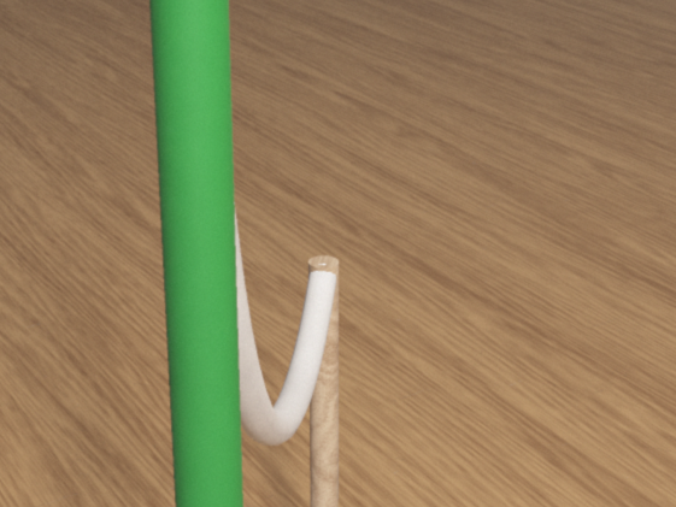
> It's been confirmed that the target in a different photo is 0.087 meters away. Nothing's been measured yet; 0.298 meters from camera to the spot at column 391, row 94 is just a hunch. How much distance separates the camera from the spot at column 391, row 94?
1.482 meters
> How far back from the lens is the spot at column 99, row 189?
1.224 meters
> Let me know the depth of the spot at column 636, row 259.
1.086 meters
